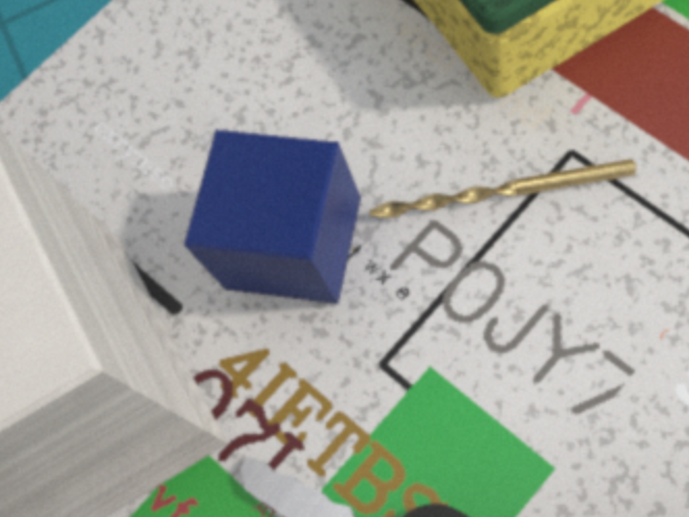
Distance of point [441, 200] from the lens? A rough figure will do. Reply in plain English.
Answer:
Approximately 7 in.
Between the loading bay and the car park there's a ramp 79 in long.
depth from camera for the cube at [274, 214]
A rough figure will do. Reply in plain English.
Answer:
Approximately 6 in.
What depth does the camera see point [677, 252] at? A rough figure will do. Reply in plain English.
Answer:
Roughly 6 in from the viewpoint.
